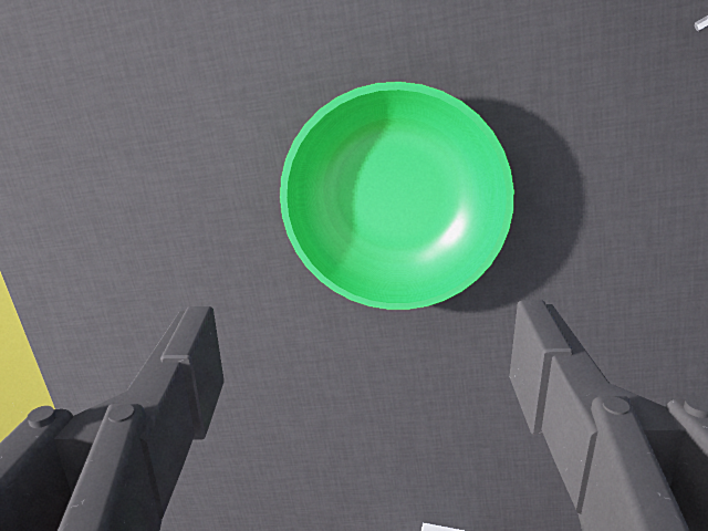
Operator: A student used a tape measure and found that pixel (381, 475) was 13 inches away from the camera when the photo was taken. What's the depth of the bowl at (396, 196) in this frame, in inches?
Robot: 10.5 inches.
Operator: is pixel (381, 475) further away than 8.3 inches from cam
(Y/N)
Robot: Y.
